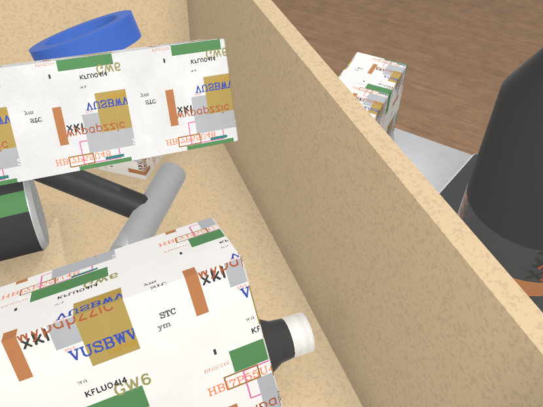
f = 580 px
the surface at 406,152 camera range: 66.7 cm
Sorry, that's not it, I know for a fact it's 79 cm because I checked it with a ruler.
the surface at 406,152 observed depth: 79 cm
